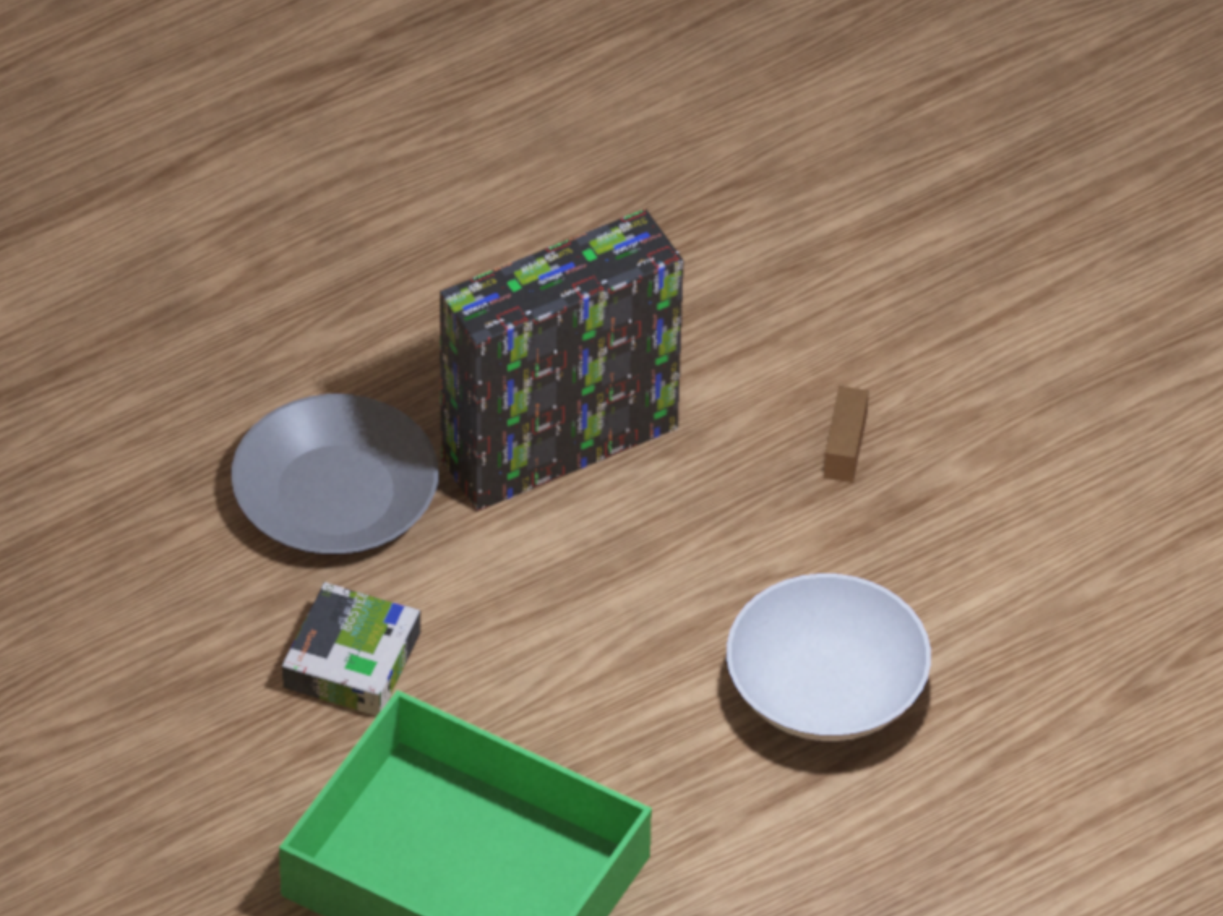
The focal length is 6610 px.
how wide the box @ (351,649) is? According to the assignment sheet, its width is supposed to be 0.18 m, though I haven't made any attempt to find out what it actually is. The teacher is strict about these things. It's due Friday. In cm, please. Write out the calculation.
Distance ≈ 490.3 cm
Edge pixels: (299, 633), (405, 665)
Size in pixels = √((405 - 299)² + (665 - 633)²) = 111 px
Physical size = distance × size in pixels / focal length = 490.3 × 111 / 6610 = 8.2 cm
